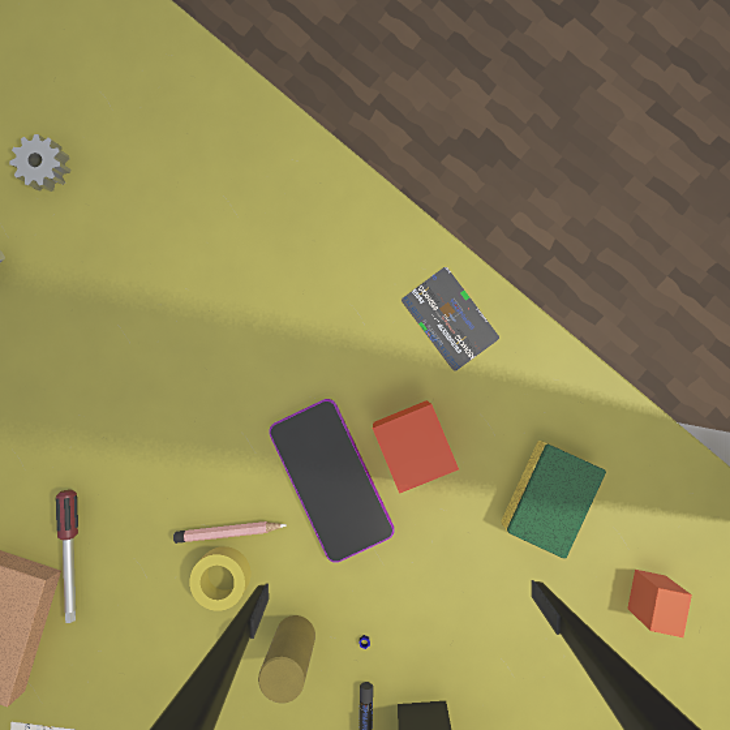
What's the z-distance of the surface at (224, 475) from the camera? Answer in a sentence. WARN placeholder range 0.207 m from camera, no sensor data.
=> The camera sees the surface at (224, 475) at a depth of 0.441 m.
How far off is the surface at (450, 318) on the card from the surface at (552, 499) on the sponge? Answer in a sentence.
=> The surface at (552, 499) on the sponge and the surface at (450, 318) on the card are 0.186 m apart.
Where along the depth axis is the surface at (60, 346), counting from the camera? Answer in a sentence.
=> In camera coordinates, the surface at (60, 346) has a depth of 0.448 m.
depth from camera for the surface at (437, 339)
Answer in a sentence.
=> The range from the camera to the surface at (437, 339) is 0.433 m.
